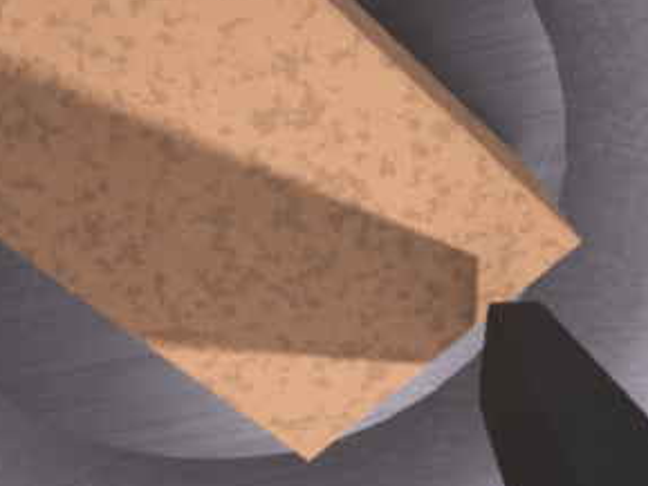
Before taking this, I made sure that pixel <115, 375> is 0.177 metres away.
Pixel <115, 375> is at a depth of 0.177 metres.
